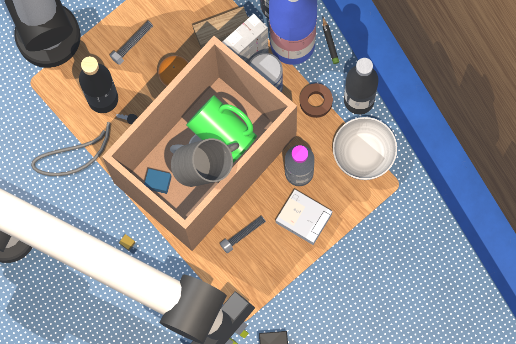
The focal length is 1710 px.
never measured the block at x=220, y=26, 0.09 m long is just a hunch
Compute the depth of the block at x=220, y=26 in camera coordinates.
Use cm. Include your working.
Actual size: about 10.6 cm
Edge pixels: (196, 37), (248, 17)
Size in the image = sqrt((248 - 196)^2 + (37 - 17)^2) = 56 px
Depth = focal length * actual size / size in the image = 1710 * 10.6 / 56 = 323.7 cm
